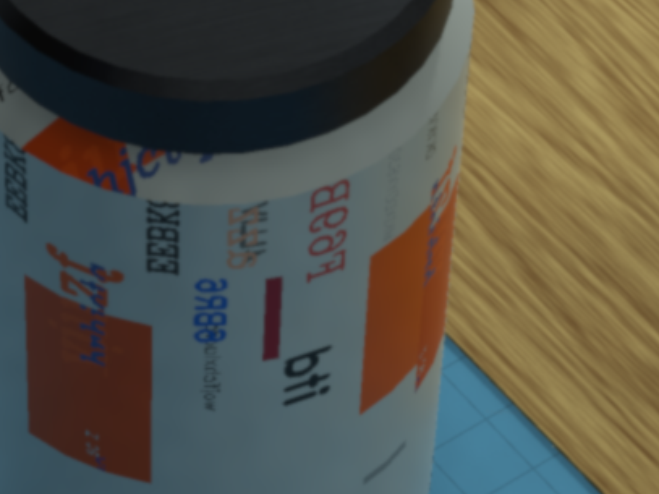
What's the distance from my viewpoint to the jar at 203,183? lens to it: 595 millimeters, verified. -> That's 595 millimeters.
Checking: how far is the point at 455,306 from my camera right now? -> The camera is 728 millimeters from the point at 455,306.
